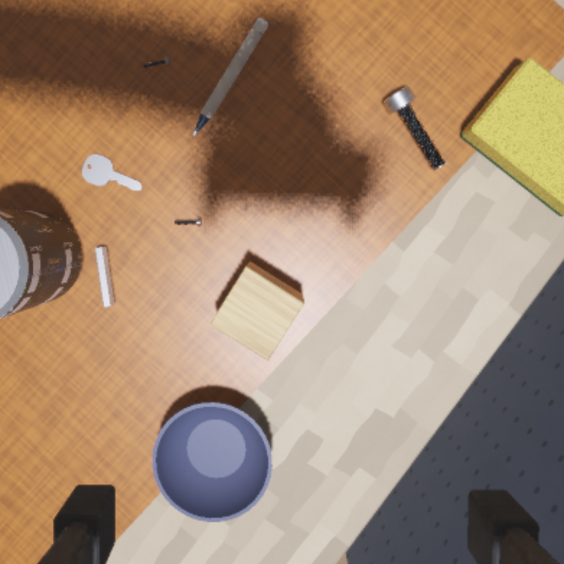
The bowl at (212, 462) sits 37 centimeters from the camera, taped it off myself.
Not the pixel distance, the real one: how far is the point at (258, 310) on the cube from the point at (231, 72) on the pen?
13.6 centimeters

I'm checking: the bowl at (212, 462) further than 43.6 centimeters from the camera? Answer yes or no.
No

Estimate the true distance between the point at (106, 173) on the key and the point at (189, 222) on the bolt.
5.7 centimeters

